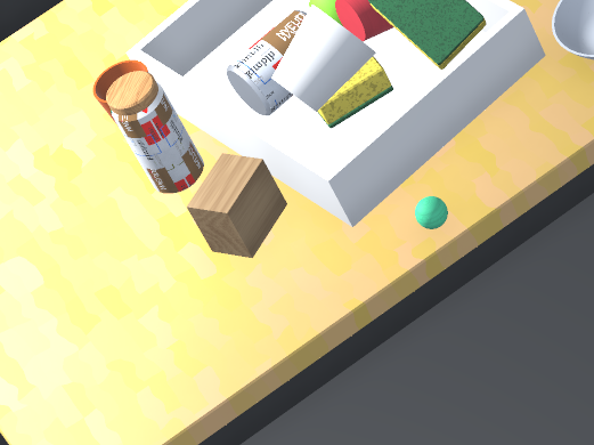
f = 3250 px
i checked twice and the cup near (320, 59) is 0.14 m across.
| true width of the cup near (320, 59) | 0.14 m |
